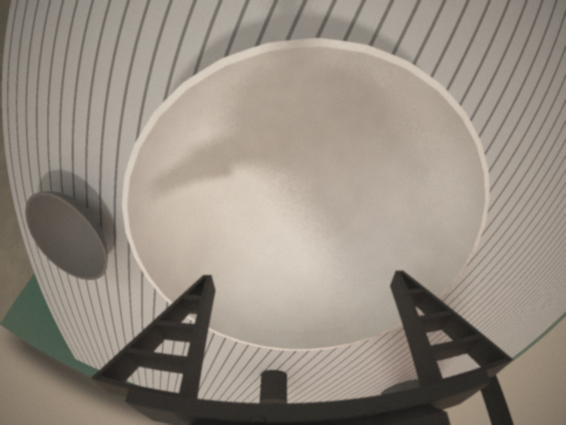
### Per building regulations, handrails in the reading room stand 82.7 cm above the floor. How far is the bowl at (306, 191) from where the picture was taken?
18.2 cm from the camera.

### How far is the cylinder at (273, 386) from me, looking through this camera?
I'd say 32.1 cm.

